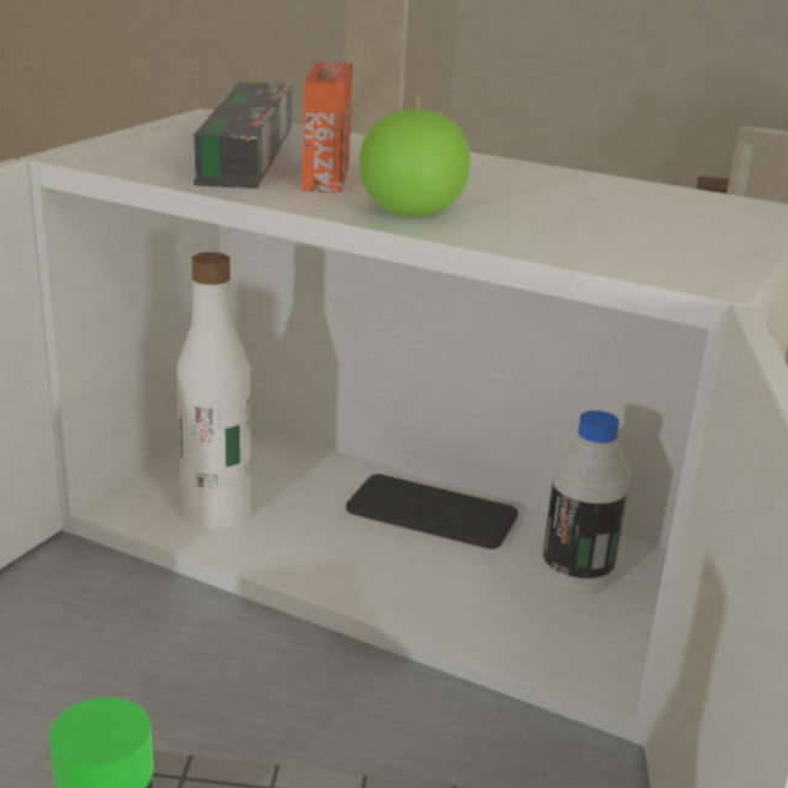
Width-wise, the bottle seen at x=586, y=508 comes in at 5.5 cm.
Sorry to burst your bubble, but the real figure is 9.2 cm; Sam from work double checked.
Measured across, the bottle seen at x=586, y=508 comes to 9.2 cm.
